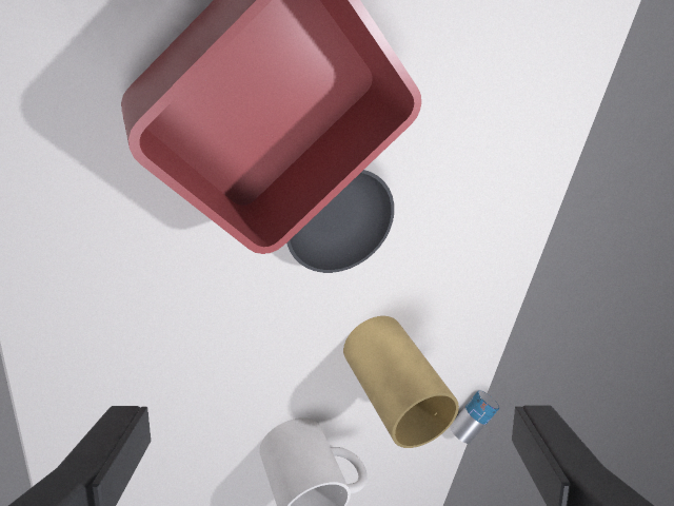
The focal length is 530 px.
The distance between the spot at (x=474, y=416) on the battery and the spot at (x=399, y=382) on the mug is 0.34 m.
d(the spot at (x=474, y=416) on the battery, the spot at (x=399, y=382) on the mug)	0.34 m
